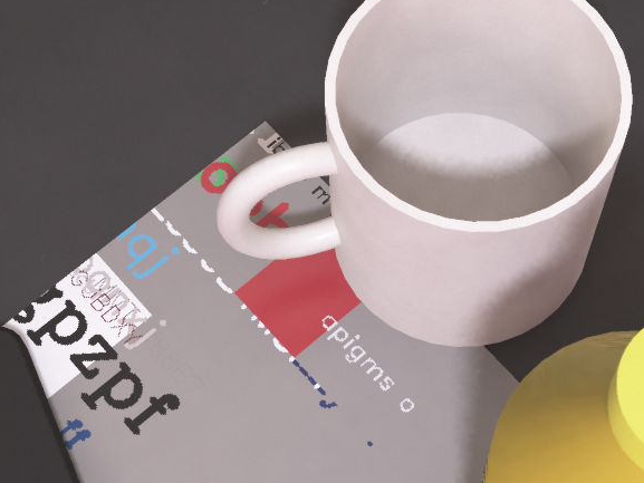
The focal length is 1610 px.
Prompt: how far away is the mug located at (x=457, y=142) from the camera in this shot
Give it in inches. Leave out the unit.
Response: 21.7

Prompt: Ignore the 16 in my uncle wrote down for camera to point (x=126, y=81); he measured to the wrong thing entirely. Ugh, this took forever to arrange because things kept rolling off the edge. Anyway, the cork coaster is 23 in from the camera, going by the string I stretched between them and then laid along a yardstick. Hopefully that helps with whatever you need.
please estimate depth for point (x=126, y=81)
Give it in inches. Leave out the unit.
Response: 22.4

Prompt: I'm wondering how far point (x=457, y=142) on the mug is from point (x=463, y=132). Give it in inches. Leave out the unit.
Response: 0.2

